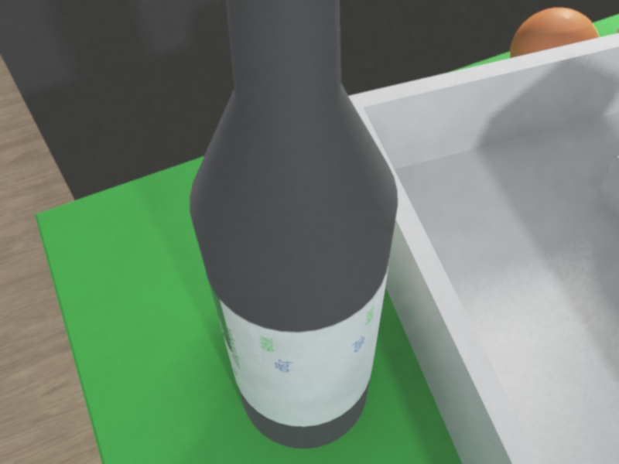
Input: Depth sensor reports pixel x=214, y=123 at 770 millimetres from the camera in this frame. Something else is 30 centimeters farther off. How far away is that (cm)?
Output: 107 centimeters
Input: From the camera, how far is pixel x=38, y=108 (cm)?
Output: 65.1 centimeters
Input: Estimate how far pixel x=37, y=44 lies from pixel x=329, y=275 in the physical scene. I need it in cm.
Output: 52.3 centimeters
